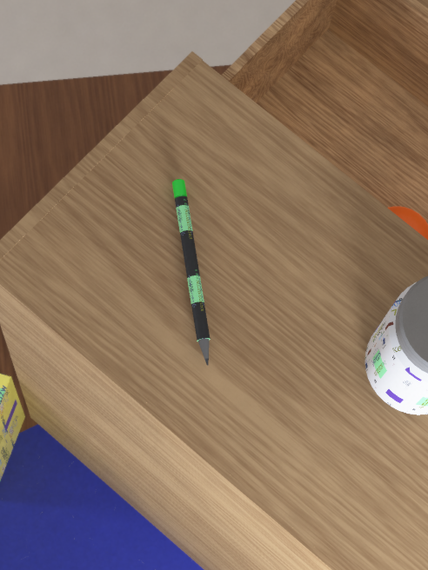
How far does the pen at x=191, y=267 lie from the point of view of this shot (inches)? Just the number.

34.3

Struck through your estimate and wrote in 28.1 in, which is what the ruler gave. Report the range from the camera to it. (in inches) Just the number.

28.1

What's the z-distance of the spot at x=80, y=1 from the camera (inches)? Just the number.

80.3

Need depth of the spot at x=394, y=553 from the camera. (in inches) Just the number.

26.6

